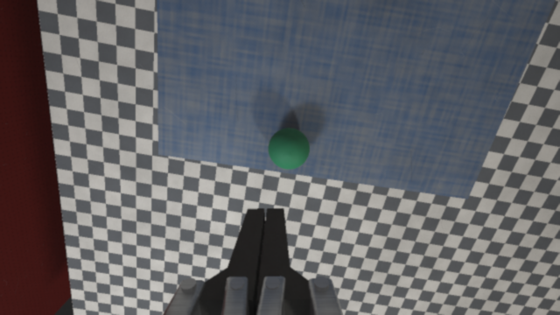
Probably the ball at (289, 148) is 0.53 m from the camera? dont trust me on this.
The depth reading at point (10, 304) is 0.56 m.
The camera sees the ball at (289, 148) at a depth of 0.23 m.
